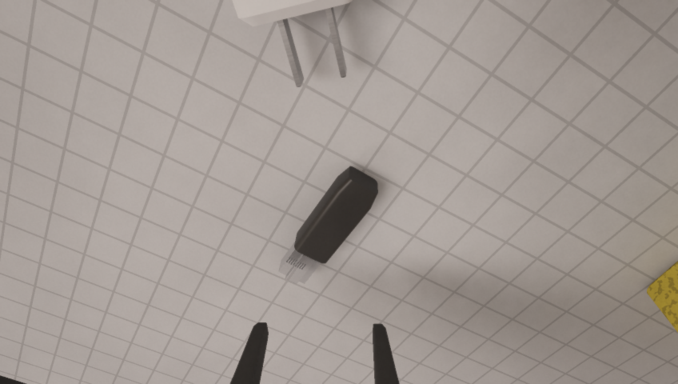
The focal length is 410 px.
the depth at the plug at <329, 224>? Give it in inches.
5.7
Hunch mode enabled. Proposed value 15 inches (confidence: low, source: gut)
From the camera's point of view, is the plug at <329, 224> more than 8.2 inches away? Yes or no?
No.
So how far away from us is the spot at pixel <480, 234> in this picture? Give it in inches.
6.2
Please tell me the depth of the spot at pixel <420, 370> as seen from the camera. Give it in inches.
8
